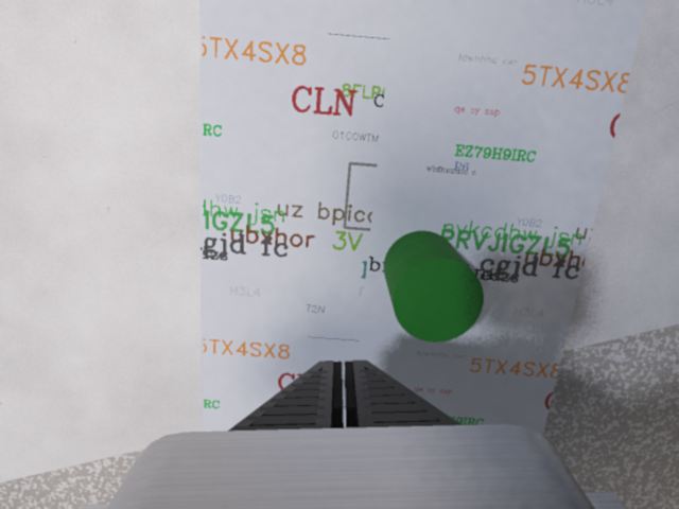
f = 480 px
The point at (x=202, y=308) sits 20 cm from the camera.
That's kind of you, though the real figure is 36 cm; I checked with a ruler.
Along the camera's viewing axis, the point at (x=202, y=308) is 36 cm out.
